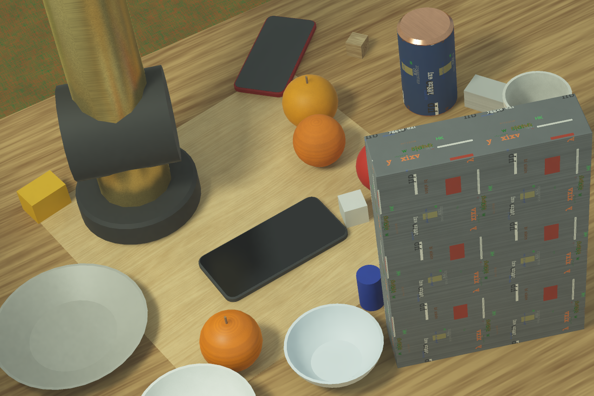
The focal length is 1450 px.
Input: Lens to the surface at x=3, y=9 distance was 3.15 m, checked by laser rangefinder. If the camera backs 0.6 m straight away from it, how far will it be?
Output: 3.75 m
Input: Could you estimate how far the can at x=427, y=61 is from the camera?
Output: 1.68 m
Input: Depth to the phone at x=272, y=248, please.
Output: 1.63 m
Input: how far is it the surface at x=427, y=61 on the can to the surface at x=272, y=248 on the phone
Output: 0.29 m
